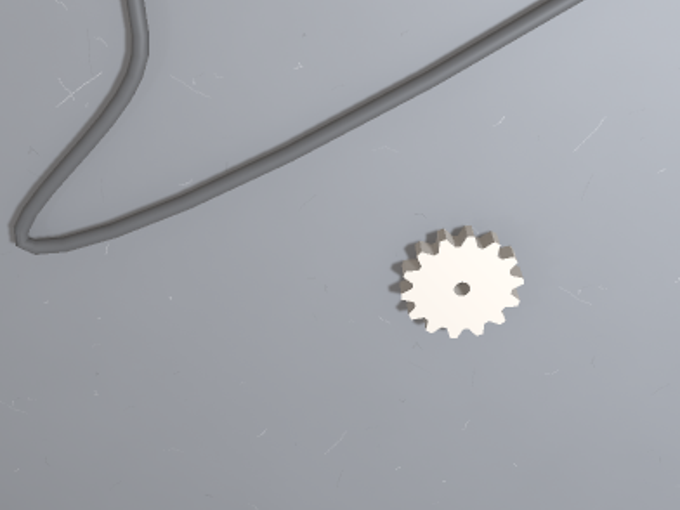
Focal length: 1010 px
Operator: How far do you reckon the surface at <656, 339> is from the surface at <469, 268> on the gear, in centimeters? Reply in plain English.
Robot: It comes to 9 centimetres.
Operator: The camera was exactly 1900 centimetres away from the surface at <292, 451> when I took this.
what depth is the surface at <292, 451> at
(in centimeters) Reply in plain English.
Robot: About 45.2 centimetres, going by the photo. Is 1900 centimetres a typo?
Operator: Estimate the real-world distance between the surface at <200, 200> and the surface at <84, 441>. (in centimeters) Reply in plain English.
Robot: Straight line: 14 centimetres.
